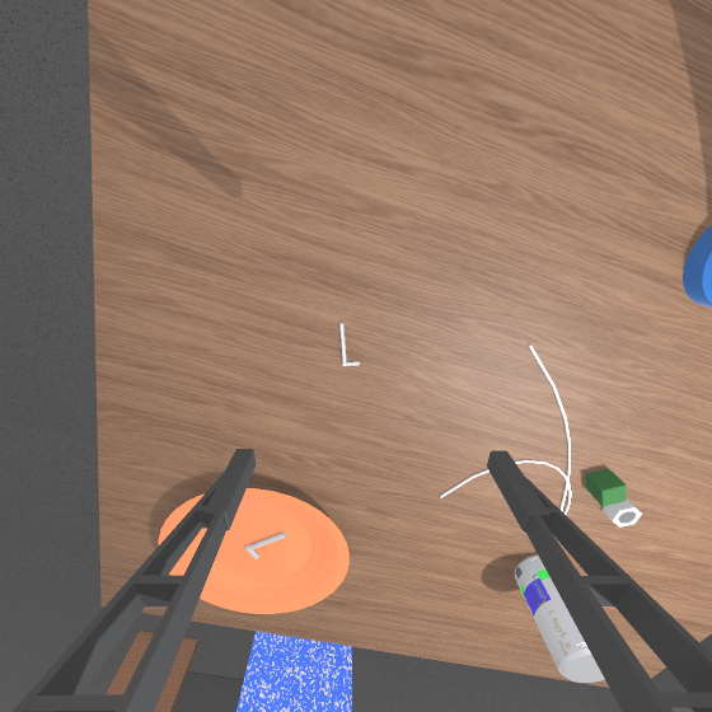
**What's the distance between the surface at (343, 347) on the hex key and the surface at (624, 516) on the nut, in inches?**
17.1

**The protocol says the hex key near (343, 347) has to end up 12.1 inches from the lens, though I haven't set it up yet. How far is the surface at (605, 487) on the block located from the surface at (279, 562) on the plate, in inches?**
17.1

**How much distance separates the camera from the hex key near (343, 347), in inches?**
11.8

